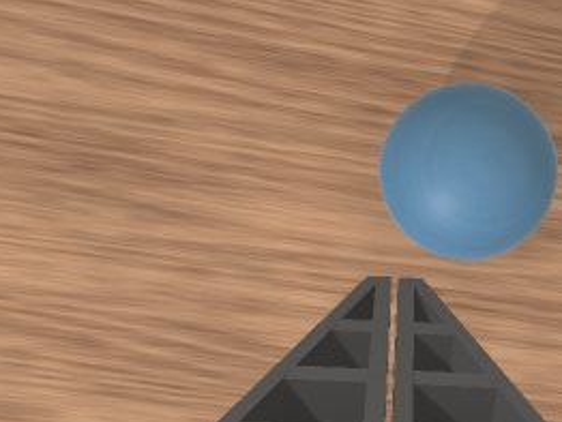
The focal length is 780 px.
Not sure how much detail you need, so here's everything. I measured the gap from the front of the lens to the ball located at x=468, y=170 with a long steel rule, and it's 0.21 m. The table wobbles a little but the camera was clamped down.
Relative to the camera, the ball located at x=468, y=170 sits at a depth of 0.21 m.
